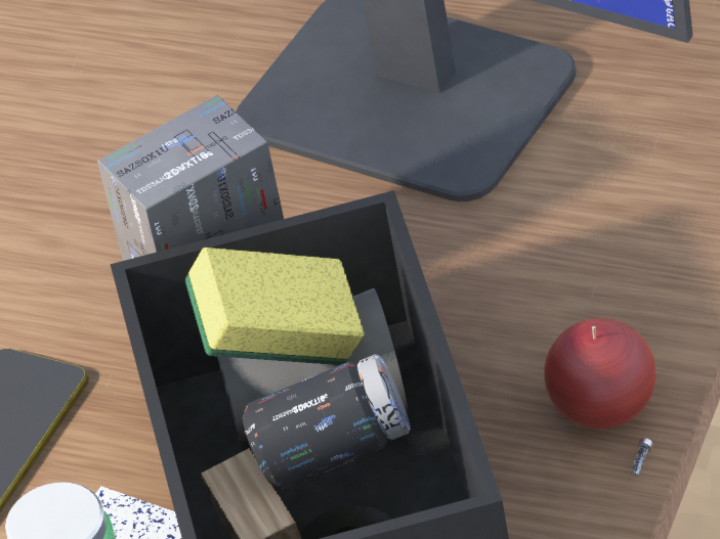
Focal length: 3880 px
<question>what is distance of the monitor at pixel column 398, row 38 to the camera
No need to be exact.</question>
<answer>2.9m.</answer>
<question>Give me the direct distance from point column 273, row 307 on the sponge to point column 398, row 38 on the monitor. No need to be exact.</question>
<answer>0.4m.</answer>
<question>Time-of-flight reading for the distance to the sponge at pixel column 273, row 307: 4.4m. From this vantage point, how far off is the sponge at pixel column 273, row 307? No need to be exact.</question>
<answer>4.4m.</answer>
